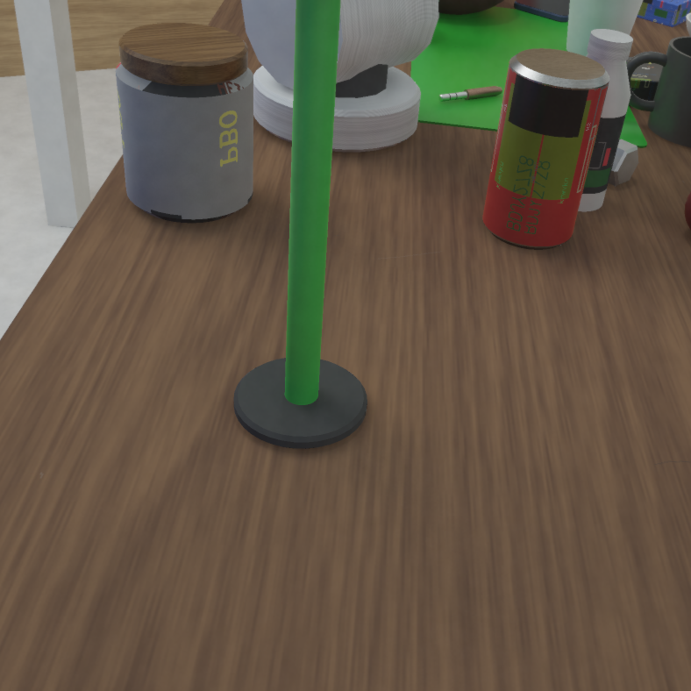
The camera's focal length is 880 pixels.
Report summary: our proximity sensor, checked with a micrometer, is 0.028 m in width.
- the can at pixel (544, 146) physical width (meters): 0.06
